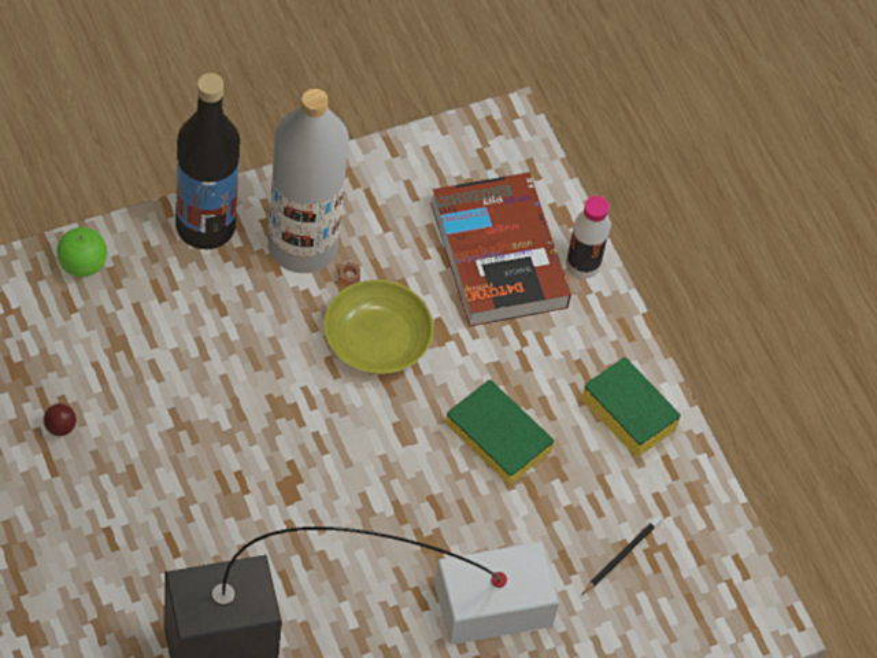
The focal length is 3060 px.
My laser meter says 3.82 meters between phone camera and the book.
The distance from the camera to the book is 3.82 meters.
